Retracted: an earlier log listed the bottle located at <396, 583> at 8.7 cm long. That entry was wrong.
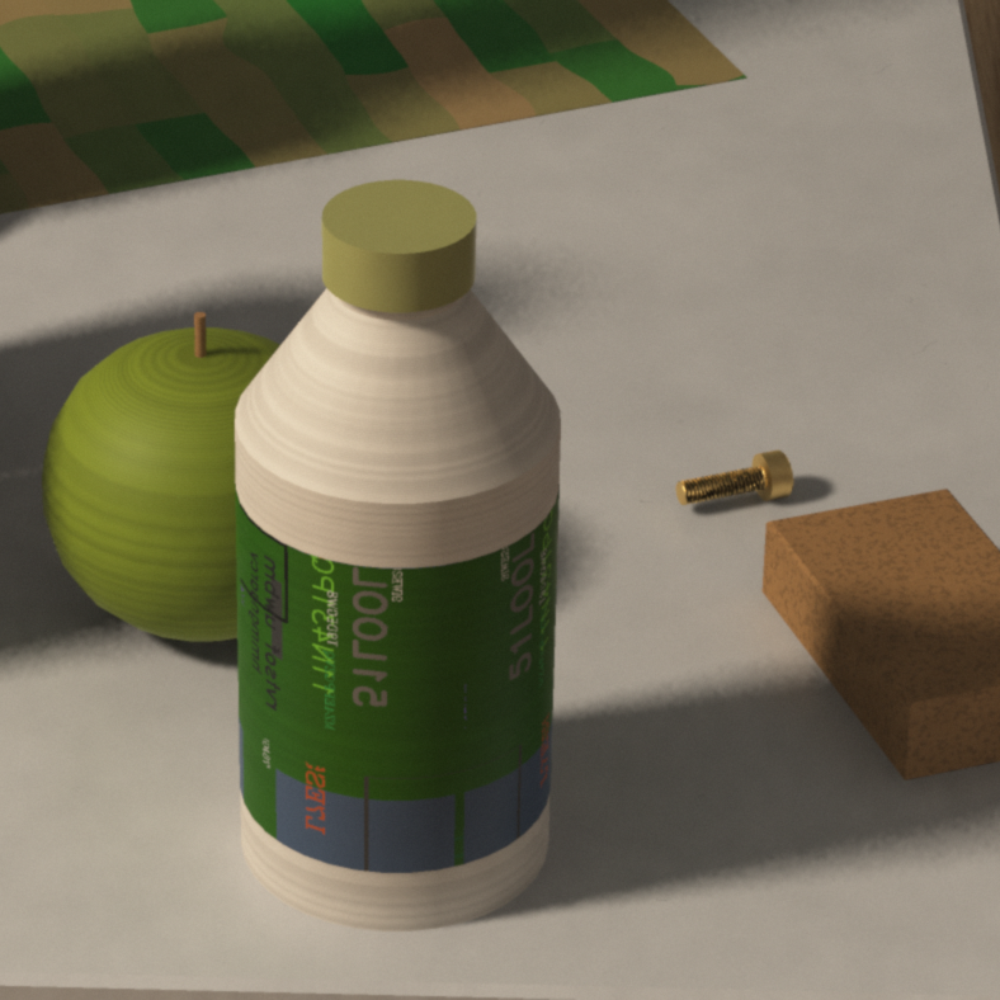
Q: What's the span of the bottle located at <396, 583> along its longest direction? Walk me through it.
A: Depth ≈ 89.6 cm
Endpoints: (397, 180), (397, 930)
Size in pixels = 930 - 180 = 750 px
Focal length ≈ 4470 px
Actual size = depth · size in pixels / focal length = 89.6 · 750 / 4470 = 15.0 cm
